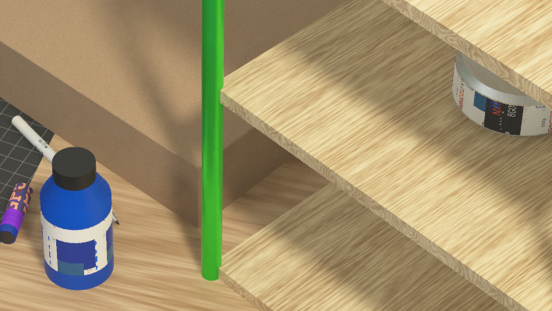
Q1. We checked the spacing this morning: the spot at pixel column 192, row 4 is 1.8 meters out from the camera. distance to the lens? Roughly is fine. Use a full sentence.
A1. Along the camera's viewing axis, the spot at pixel column 192, row 4 is 1.8 meters out.

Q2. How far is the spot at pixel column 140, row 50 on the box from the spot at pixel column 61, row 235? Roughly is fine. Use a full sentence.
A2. Going straight from the spot at pixel column 140, row 50 on the box to the spot at pixel column 61, row 235 covers 0.2 meters.

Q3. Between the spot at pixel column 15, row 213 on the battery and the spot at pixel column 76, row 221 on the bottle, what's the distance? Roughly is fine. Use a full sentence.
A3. Measured in 3D, the distance from the spot at pixel column 15, row 213 on the battery to the spot at pixel column 76, row 221 on the bottle is 0.1 meters.

